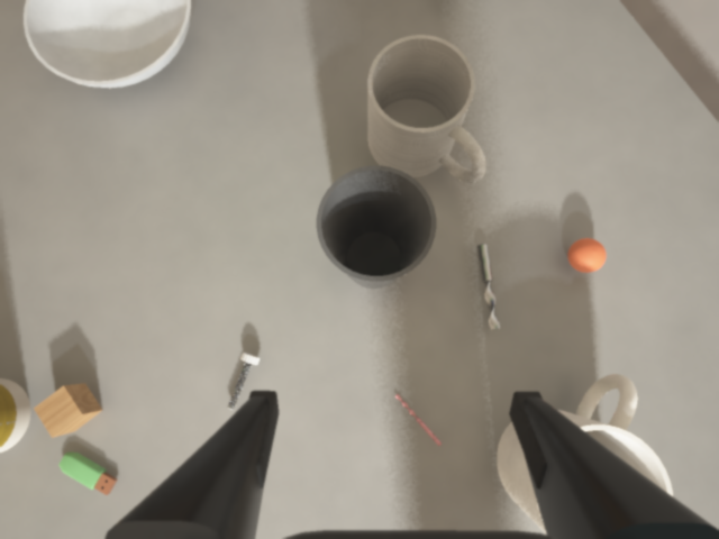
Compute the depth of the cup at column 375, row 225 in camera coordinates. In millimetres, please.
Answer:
365
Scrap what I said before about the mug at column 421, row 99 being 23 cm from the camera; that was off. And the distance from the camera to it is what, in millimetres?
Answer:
399
